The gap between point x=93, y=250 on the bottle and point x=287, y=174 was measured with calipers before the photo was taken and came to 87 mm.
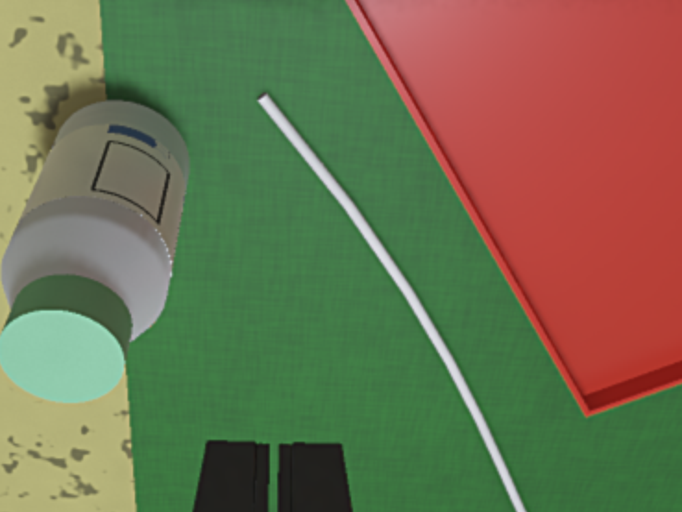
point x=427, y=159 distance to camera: 280 mm
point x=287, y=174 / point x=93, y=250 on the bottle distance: 87 mm
